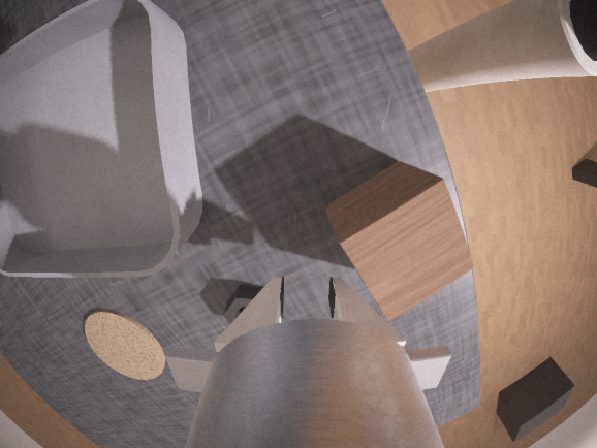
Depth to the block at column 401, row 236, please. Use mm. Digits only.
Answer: 124
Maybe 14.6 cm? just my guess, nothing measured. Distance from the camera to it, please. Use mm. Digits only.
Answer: 124
